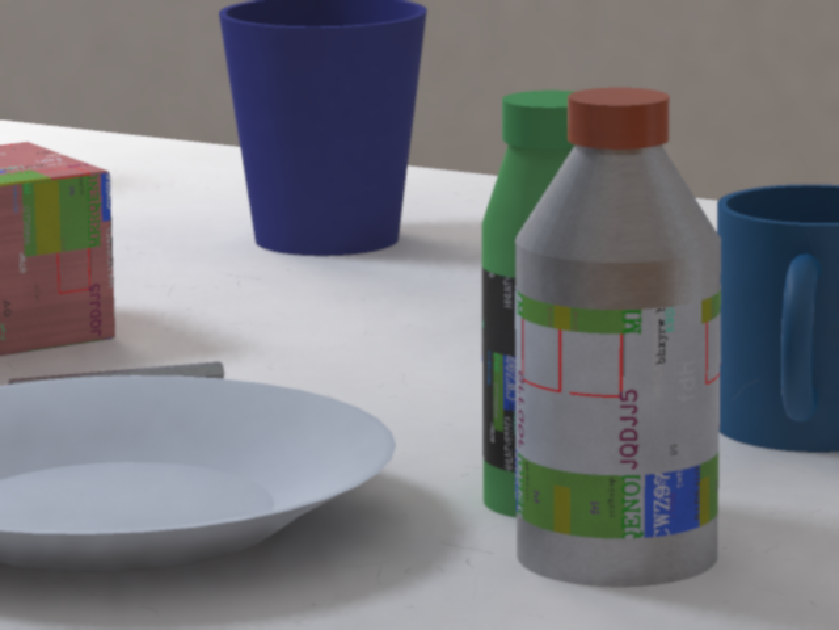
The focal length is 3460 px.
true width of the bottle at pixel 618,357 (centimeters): 6
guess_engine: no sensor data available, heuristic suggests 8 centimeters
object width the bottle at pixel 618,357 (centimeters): 6
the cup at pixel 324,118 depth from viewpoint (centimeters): 143
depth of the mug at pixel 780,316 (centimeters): 115
